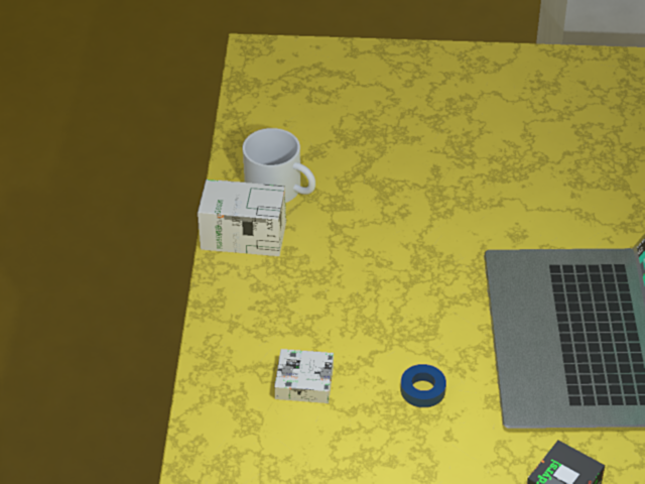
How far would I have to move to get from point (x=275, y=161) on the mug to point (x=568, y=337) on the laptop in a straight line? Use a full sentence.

Measured point to point, point (x=275, y=161) on the mug and point (x=568, y=337) on the laptop are 56 cm apart.

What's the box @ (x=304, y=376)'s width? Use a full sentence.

The span of the box @ (x=304, y=376) from edge to edge is 7 cm.

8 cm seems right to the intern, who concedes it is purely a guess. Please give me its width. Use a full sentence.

Edge to edge, the box @ (x=304, y=376) spans 7 cm.

